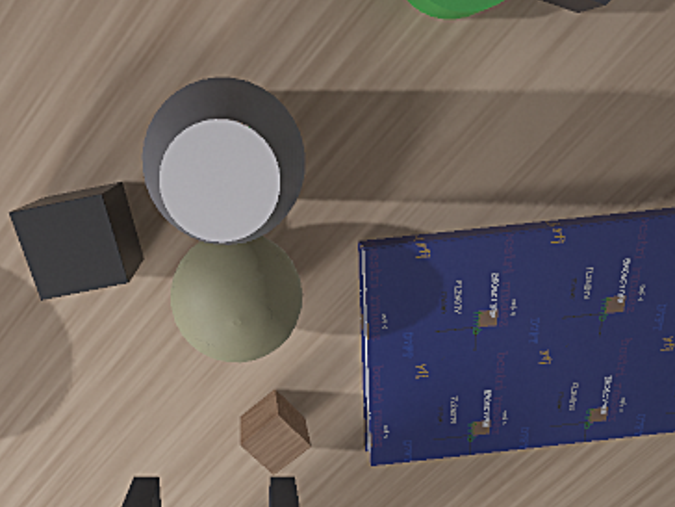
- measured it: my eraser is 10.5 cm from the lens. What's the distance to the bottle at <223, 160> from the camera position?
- 12.3 cm
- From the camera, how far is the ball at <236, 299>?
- 21.8 cm
